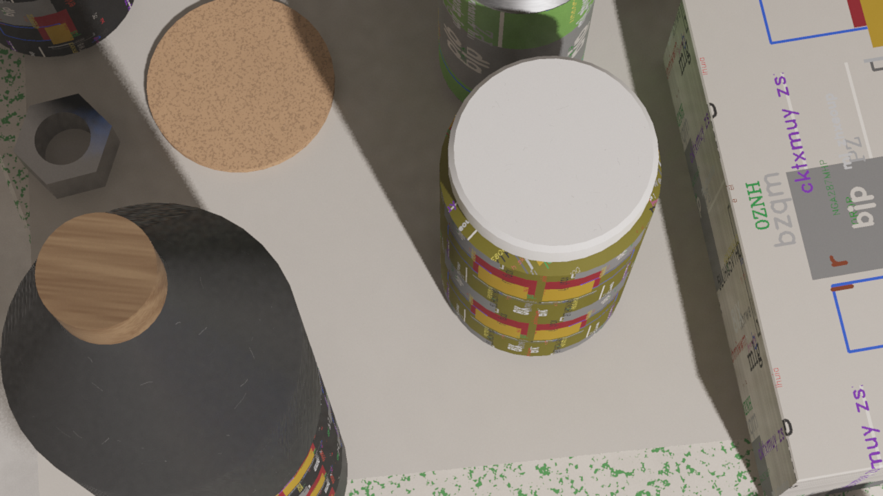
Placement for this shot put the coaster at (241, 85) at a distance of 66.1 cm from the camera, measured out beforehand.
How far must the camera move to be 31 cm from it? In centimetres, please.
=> 35.1
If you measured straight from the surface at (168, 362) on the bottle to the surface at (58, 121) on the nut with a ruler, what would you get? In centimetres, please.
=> 29.4
